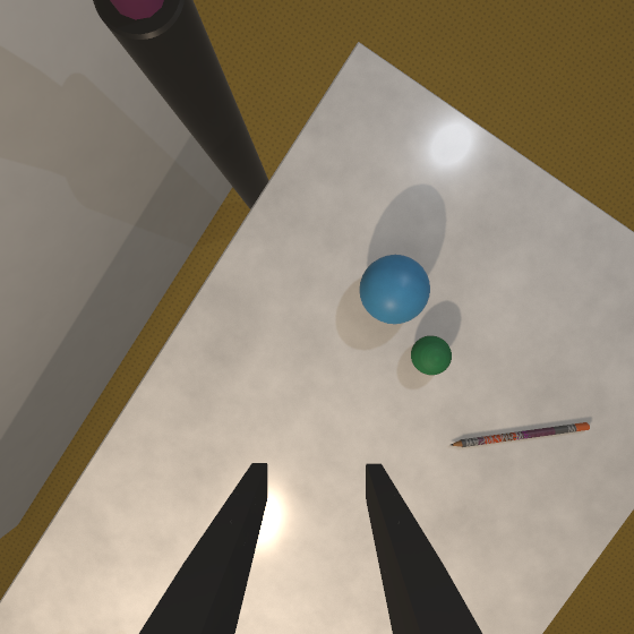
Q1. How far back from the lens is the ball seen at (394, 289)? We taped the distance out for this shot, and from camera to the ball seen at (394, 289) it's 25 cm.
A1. Seen from the camera, the ball seen at (394, 289) lies at a depth of 25 cm.

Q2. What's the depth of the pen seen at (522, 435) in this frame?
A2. The camera sees the pen seen at (522, 435) at a depth of 30.1 cm.

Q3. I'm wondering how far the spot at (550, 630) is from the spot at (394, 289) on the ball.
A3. The distance from the spot at (394, 289) on the ball to the spot at (550, 630) is 135.3 cm.

